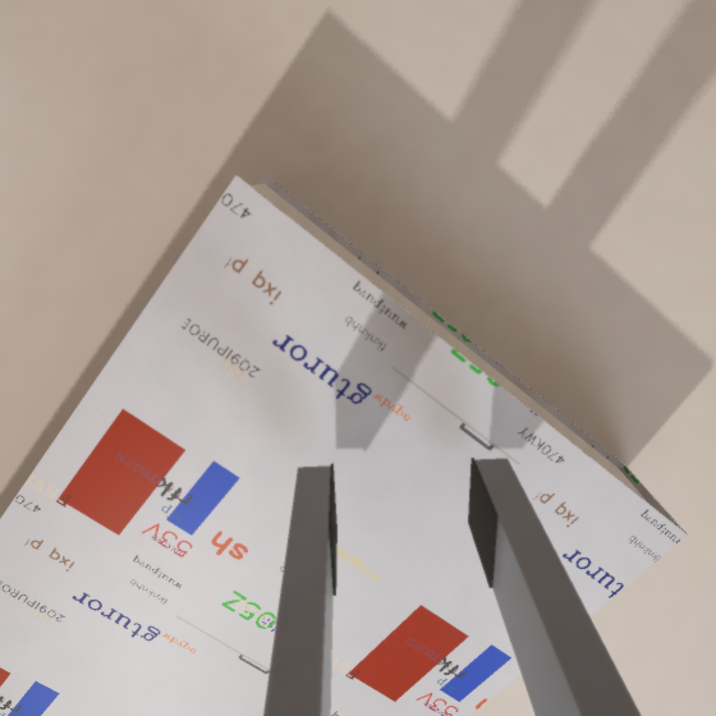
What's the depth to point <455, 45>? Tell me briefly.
I'd estimate 13 centimeters.
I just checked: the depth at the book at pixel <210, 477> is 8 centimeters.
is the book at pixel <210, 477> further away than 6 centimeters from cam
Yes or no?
yes
